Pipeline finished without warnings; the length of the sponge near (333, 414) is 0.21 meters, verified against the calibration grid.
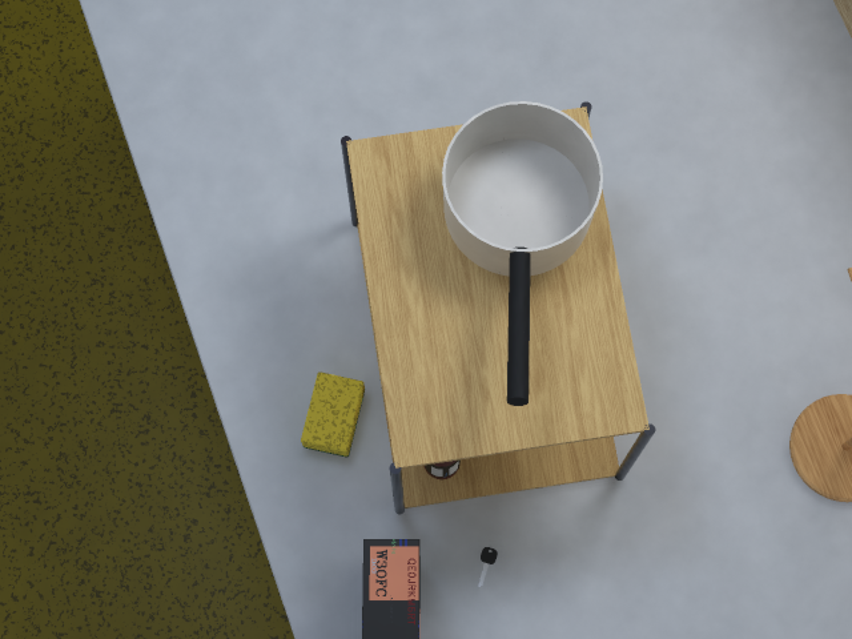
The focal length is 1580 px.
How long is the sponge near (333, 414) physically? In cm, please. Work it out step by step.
Actual size = 21.0 cm (given)
Answer: 21.0 cm
